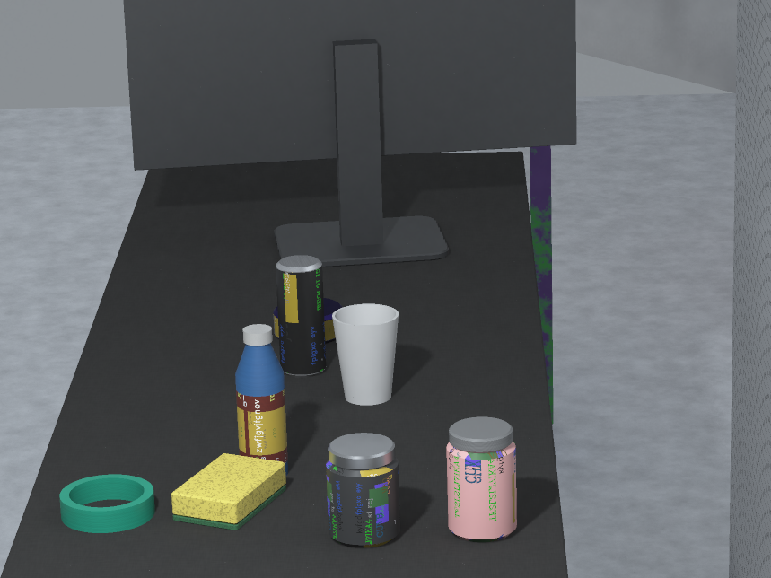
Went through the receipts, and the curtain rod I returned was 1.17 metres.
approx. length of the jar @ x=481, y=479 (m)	0.12
